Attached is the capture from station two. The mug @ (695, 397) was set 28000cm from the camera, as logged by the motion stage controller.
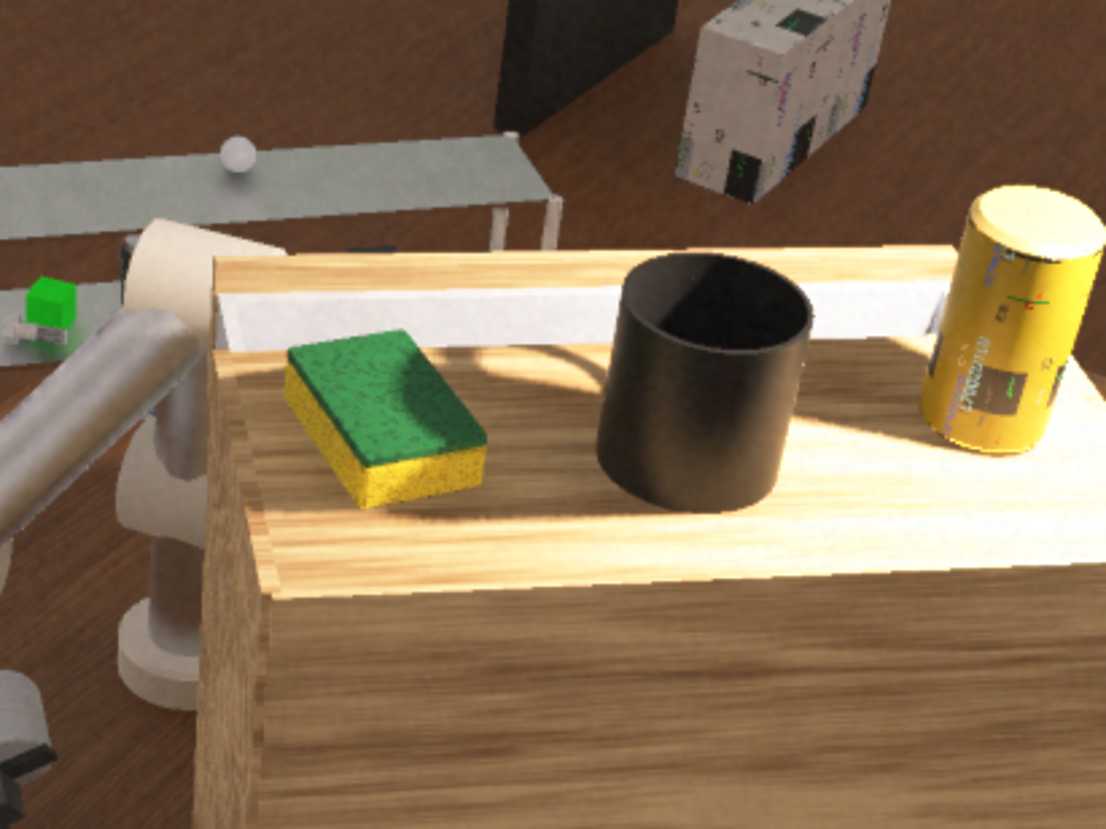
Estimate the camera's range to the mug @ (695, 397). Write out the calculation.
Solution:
28000cm can't be right, so I'll go by the picture.
Physical size: about 12.9 cm
Edges: (676, 510), (727, 257)
Apparent size = sqrt((727 - 676)^2 + (510 - 257)^2) = 258 px
Focal length: about 2290 px
Depth = focal length * physical size / apparent size = 2290 * 12.9 / 258 = 114.5 cm
